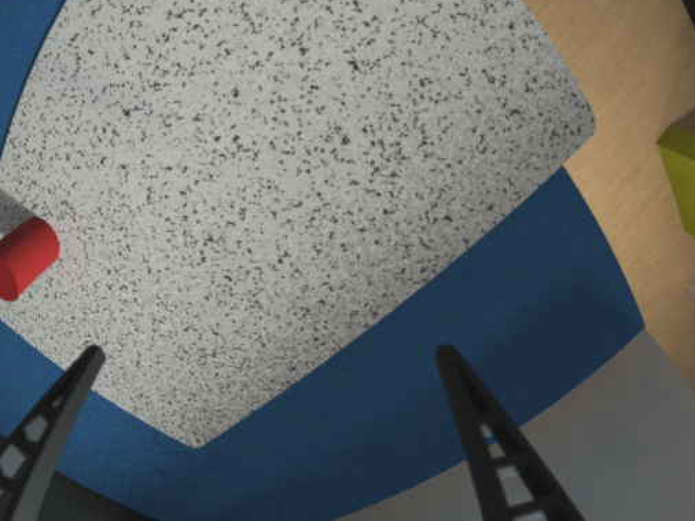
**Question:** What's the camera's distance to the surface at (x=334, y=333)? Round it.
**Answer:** approx. 0.23 m

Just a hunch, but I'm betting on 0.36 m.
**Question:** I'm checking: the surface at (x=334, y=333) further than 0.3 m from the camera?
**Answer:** no

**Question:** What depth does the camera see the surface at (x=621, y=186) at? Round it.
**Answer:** approx. 0.98 m

